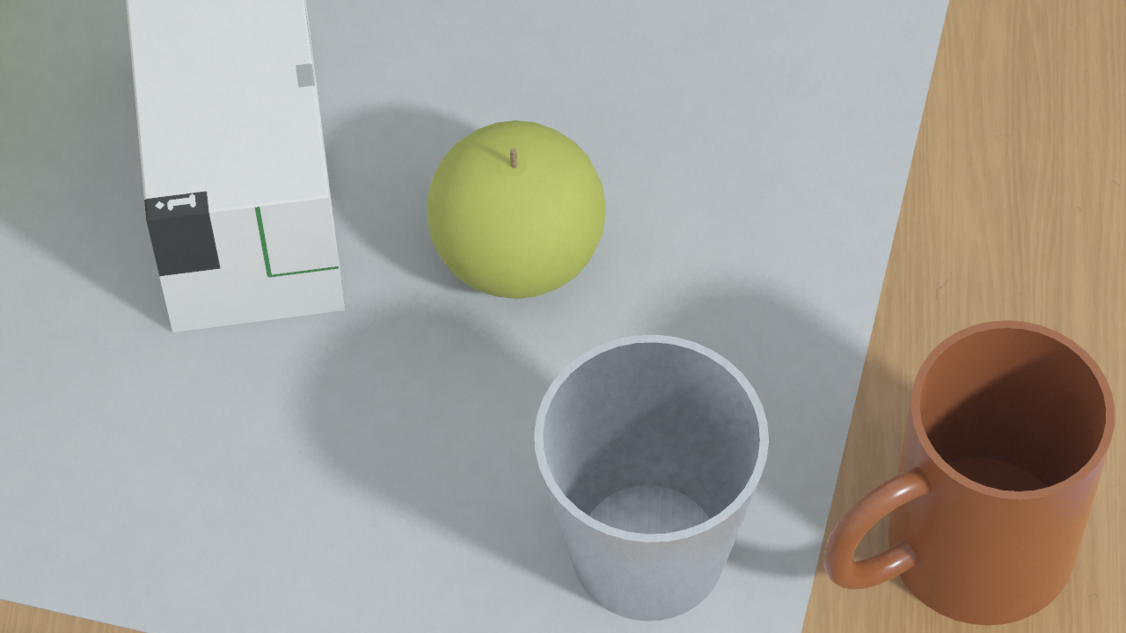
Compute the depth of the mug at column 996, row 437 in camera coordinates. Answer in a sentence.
The camera depth at the mug at column 996, row 437 is 116.7 centimetres.
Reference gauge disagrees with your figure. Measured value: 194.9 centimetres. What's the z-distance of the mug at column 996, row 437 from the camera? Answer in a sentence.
The camera is separated from the mug at column 996, row 437 by 194.9 centimetres.
